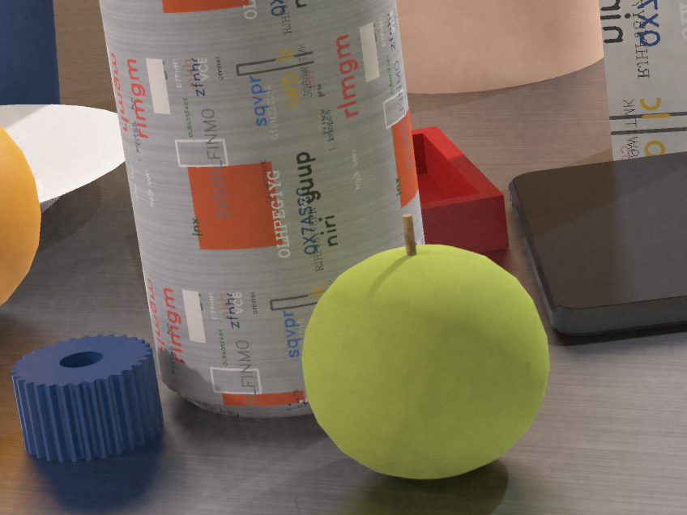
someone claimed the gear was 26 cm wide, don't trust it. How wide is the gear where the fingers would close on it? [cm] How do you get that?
Distance from the camera ≈ 62.3 cm
Endpoints: (18, 410), (157, 385)
Apparent span = √((157 - 18)² + (410 - 385)²) = 141 px
Focal length ≈ 2280 px
True span = distance from the camera · apparent span / focal length = 62.3 · 141 / 2280 = 3.9 cm
